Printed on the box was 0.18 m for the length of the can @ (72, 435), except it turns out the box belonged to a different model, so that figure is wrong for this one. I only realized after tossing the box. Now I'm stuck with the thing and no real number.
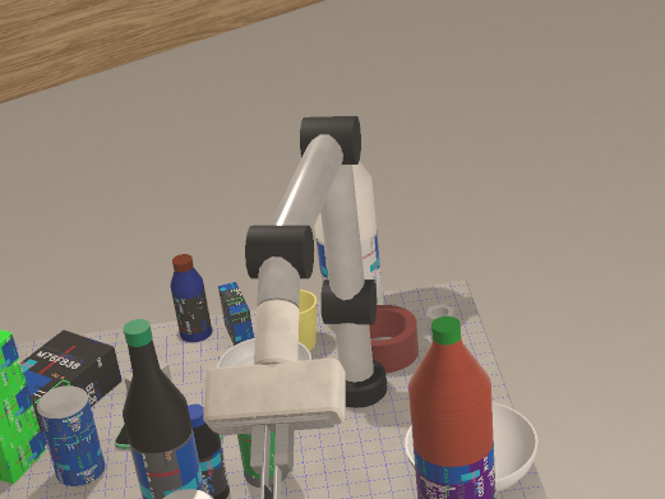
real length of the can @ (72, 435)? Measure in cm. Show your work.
Distance from the camera: about 163.1 cm
Endpoints: (58, 387), (85, 485)
Apparent span = sqrt((85 - 58)^2 + (485 - 387)^2) = 102 px
Focal length: about 1260 px
Real span = distance from the camera * apparent span / focal length = 163.1 * 102 / 1260 = 13.2 cm
